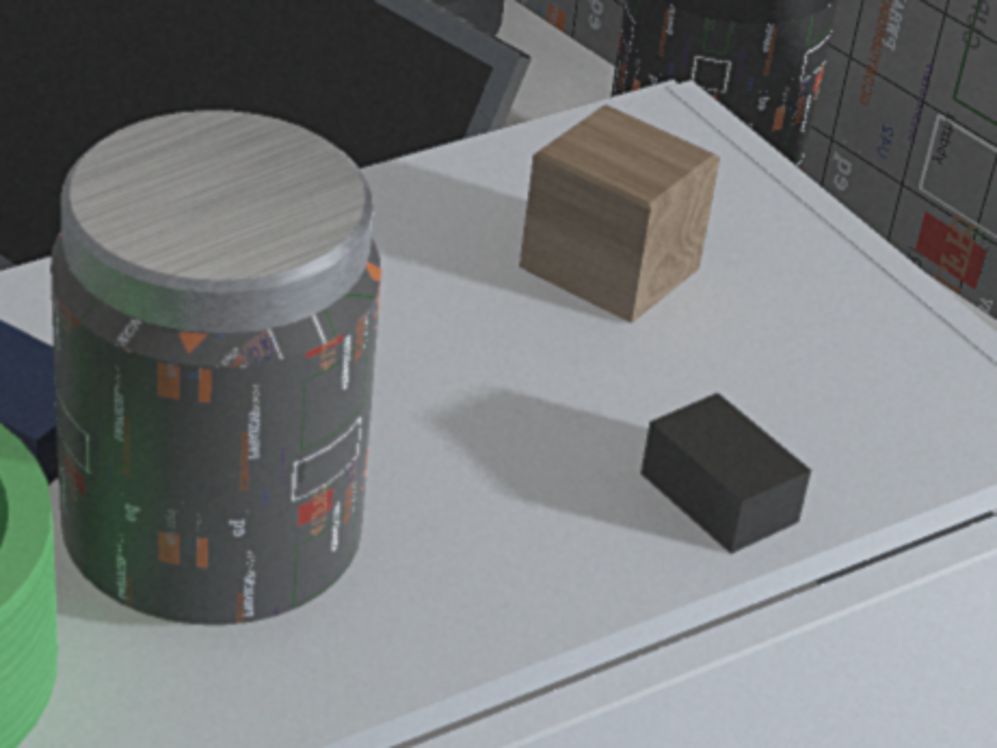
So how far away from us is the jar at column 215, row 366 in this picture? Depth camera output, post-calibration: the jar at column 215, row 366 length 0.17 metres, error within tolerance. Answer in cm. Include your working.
True size ≈ 17.0 cm, as given
Edge pixels: (215, 111), (215, 623)
Apparent size = 623 - 111 = 512 px
Focal length ≈ 2370 px
Distance from the camera = focal length · true size / apparent size = 2370 · 17.0 / 512 = 78.7 cm
